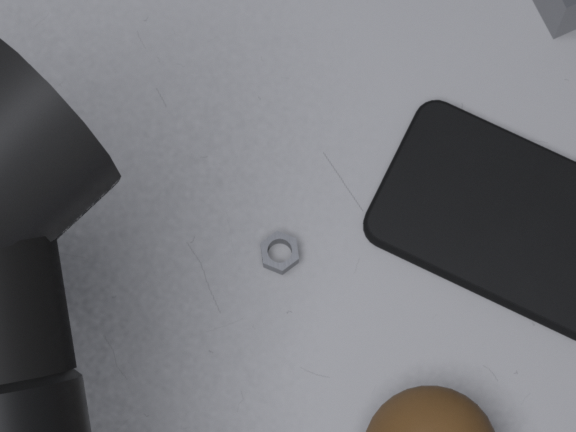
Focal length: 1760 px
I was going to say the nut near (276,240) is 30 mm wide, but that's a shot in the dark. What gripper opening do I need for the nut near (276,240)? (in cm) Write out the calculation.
Distance from the camera ≈ 77.5 cm
Edges: (261, 255), (297, 250)
Size in the image = √((297 − 261)² + (255 − 250)²) = 36 px
Real size = distance from the camera × size in the image / focal length = 77.5 × 36 / 1760 = 1.6 cm
